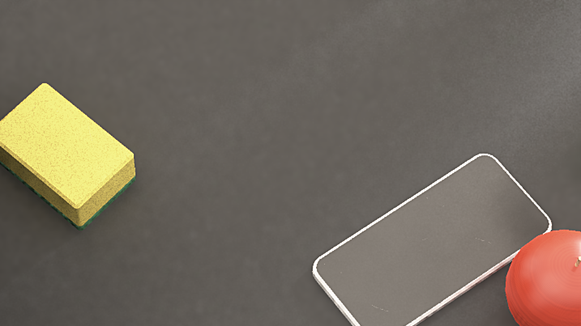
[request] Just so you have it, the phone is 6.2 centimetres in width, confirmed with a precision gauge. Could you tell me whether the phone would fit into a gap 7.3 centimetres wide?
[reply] yes
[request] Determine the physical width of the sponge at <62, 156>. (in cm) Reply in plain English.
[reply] In reality, the sponge at <62, 156> is 5.1 centimetres wide.
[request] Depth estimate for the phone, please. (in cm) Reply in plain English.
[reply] Measured from the camera, the phone is 83.6 centimetres away.
